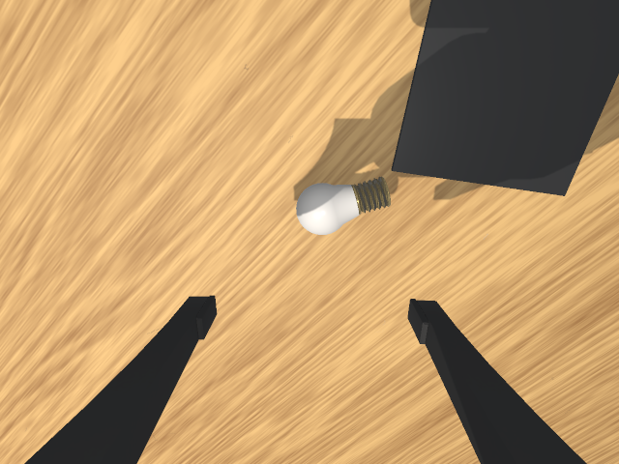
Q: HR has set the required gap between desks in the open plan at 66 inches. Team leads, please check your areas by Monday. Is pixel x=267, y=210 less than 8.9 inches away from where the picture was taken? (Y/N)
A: Y
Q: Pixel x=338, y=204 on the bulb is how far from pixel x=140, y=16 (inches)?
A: 5
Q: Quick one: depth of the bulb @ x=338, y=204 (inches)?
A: 6.1
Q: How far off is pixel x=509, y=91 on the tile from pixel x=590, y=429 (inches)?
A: 11
